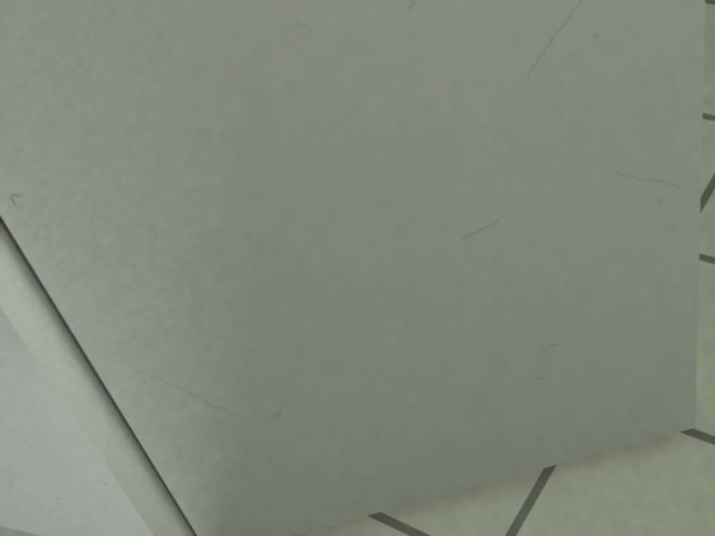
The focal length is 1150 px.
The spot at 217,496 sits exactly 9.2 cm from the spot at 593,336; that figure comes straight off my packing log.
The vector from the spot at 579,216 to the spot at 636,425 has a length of 7.6 cm.
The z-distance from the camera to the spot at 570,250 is 22.5 cm.
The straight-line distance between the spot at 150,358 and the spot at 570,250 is 8.5 cm.
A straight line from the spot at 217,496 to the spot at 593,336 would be 9.2 cm long.
